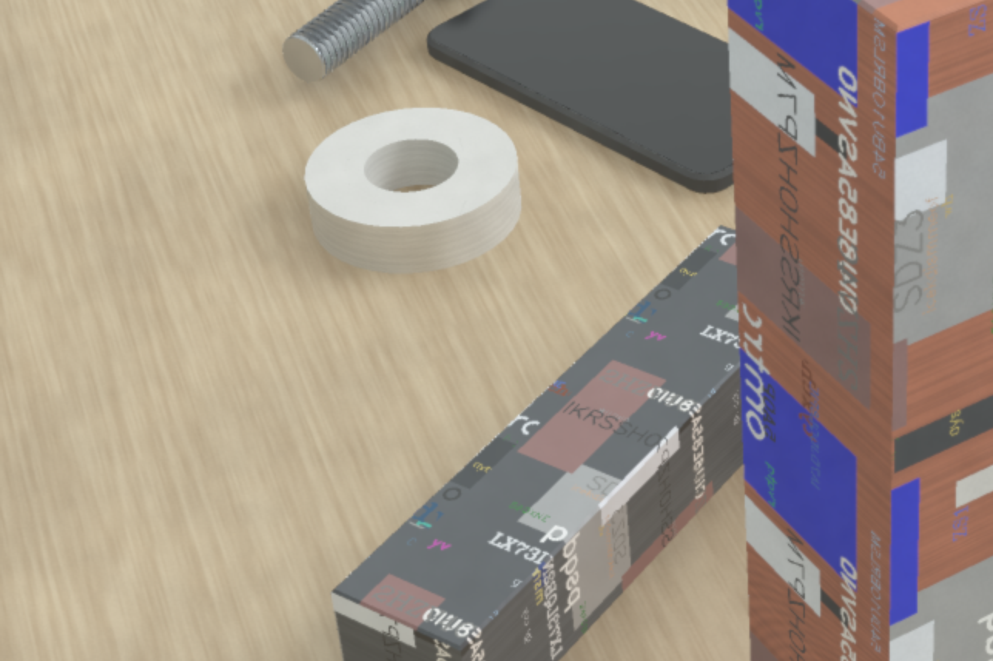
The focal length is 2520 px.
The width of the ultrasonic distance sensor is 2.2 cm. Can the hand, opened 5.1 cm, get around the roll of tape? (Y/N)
N
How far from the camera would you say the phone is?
91.6 cm
